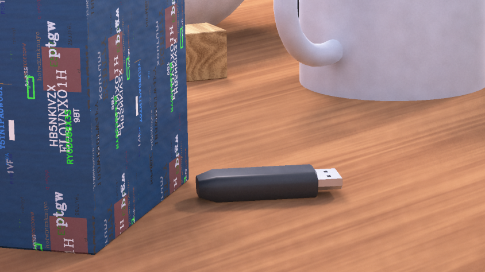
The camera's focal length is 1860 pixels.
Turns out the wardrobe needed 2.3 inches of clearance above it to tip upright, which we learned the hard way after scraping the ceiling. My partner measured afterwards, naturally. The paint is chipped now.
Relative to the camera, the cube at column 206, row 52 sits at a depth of 33.3 inches.
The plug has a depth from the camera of 25.6 inches.
